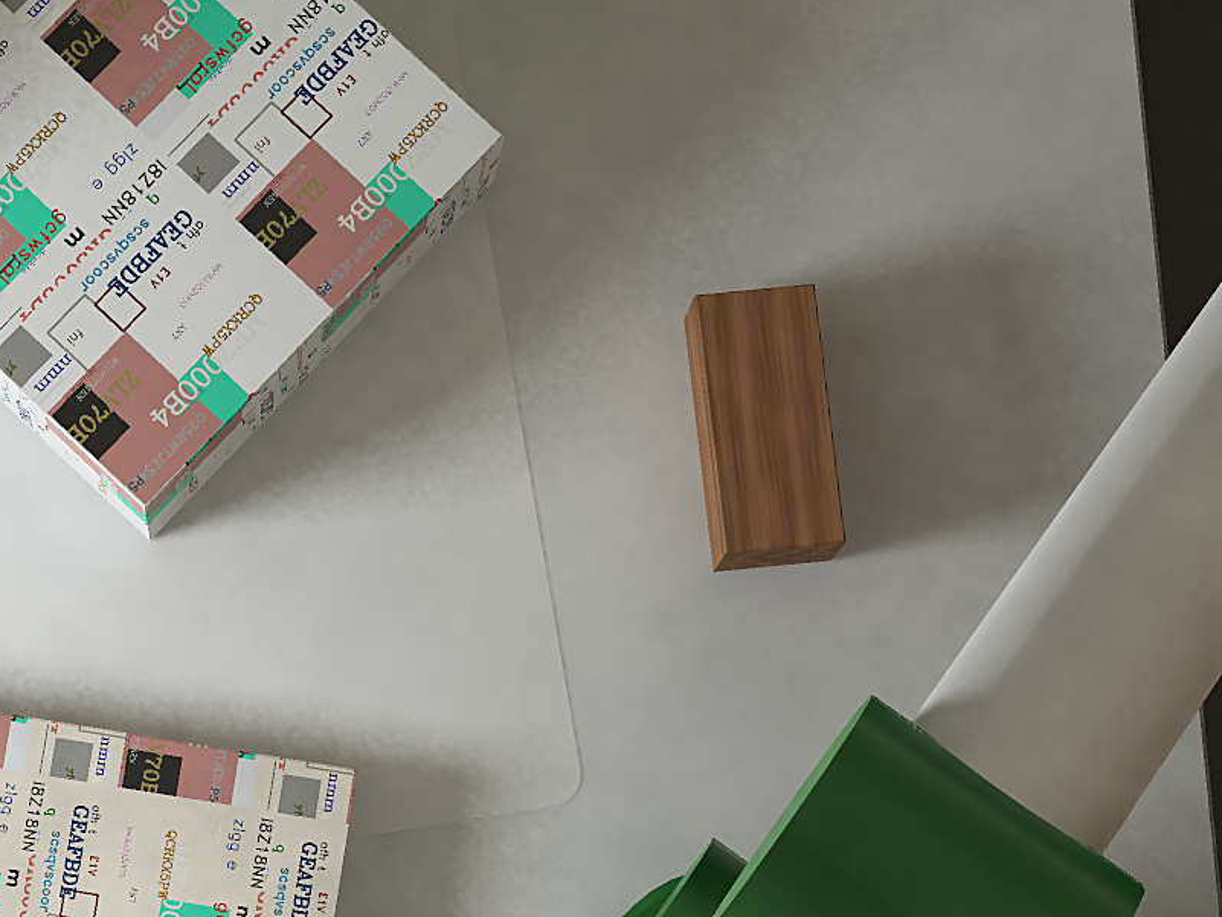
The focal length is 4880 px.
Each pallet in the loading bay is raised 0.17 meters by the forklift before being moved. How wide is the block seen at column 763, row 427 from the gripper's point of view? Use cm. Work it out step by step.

Distance from the camera ≈ 194.1 cm
Opposite edges: (697, 435), (830, 419)
Apparent size = √((830 − 697)² + (435 − 419)²) = 134 px
Physical size = distance from the camera × apparent size ÷ focal length = 194.1 × 134 ÷ 4880 = 5.3 cm
